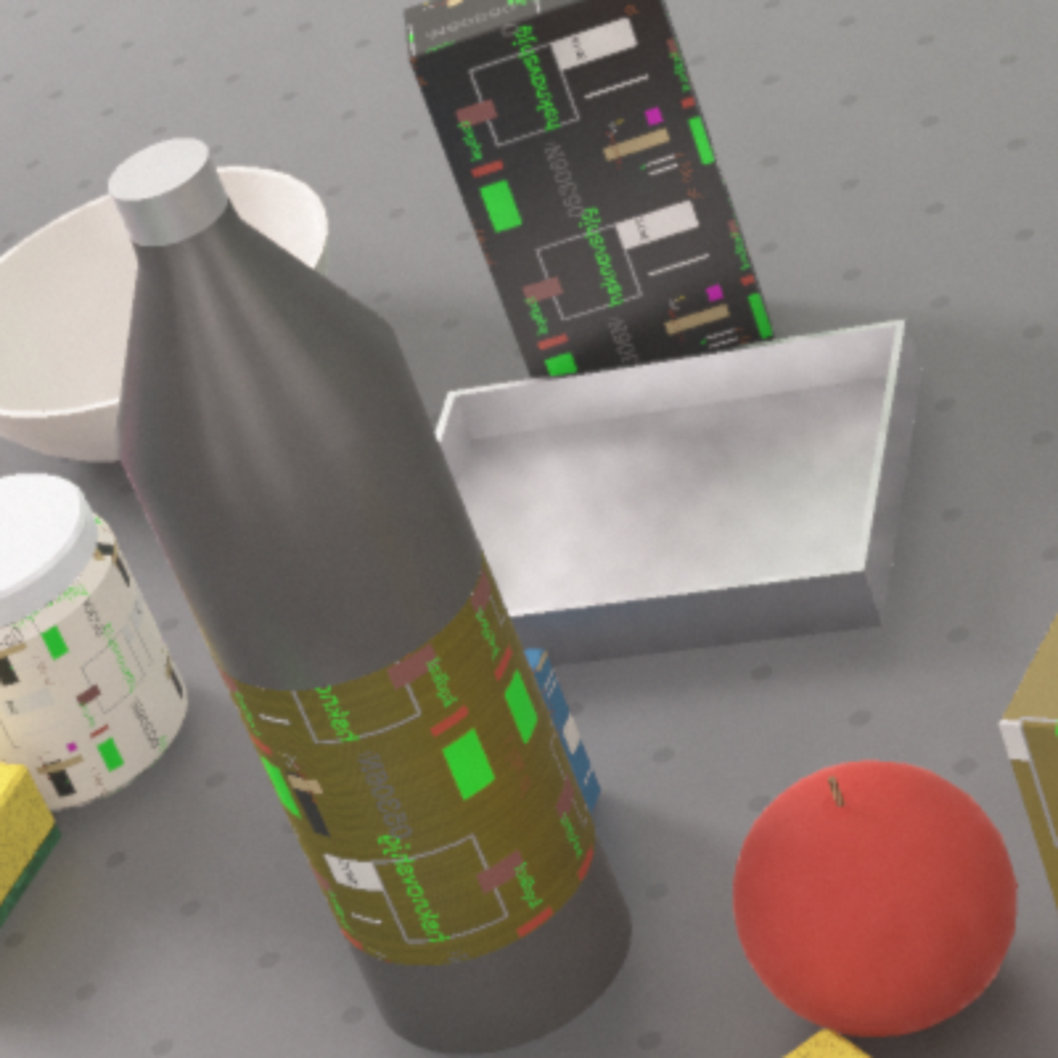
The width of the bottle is 85mm.
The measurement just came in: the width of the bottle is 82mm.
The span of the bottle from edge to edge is 82mm.
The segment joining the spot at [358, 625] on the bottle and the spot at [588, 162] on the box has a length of 341mm.
